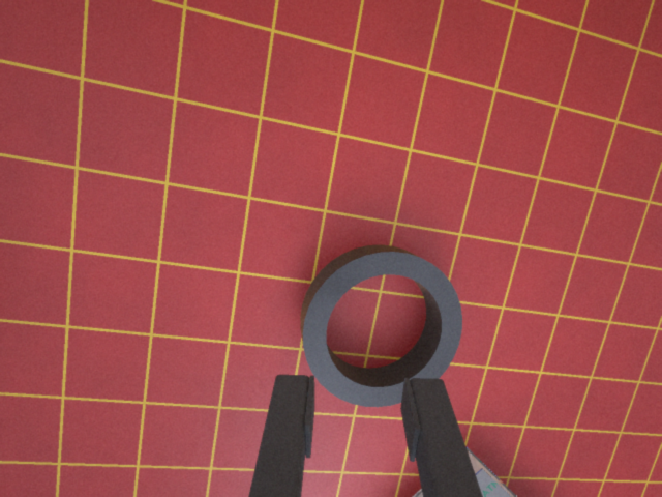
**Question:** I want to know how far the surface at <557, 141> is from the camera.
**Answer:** 9.3 in.

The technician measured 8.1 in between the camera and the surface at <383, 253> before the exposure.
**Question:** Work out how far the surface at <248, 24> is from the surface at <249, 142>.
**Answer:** 2.5 in.

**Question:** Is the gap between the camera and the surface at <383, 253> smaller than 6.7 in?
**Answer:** No.

